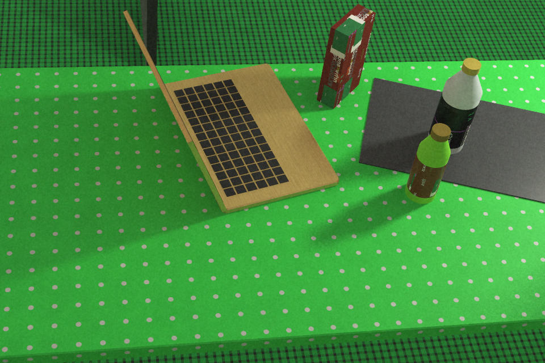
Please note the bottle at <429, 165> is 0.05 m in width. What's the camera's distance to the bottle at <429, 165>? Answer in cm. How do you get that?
Actual size ≈ 5.0 cm (your figure)
Edges: (415, 158), (445, 168)
Apparent size = √((445 - 415)² + (168 - 158)²) = 32 px
Focal length ≈ 930 px
Depth = focal length × actual size / apparent size = 930 × 5.0 / 32 = 145.3 cm
